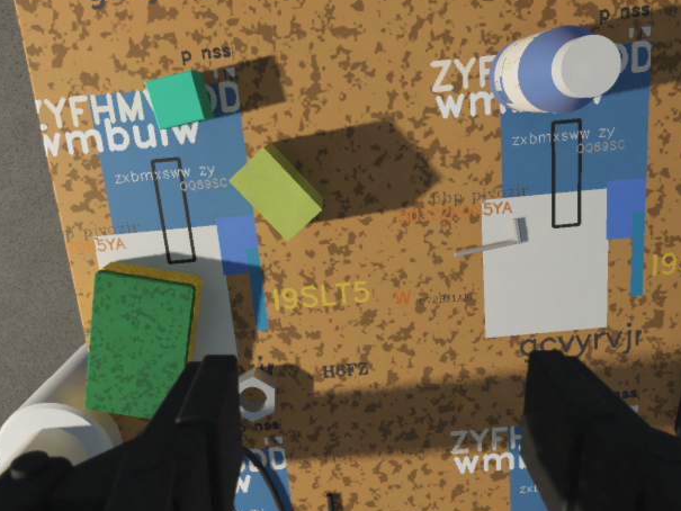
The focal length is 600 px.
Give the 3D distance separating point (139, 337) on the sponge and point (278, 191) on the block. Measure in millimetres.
147

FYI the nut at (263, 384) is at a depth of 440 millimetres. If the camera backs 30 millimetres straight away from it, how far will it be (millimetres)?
470

